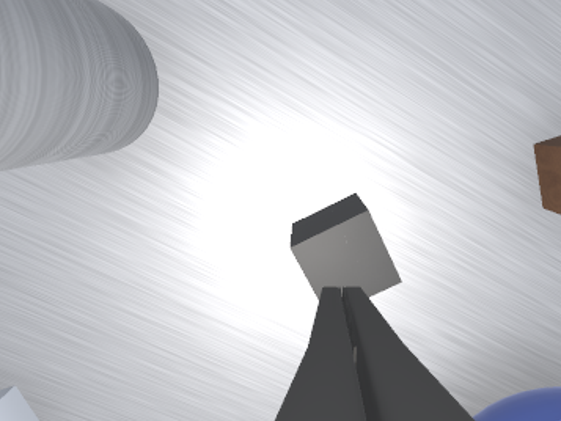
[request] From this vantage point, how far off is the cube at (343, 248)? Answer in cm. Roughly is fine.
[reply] 16 cm.
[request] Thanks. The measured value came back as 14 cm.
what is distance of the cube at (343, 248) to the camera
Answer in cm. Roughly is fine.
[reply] 14 cm.
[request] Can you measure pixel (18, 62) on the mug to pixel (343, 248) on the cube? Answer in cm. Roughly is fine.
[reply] 11 cm.
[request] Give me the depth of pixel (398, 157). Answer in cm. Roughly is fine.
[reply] 16 cm.
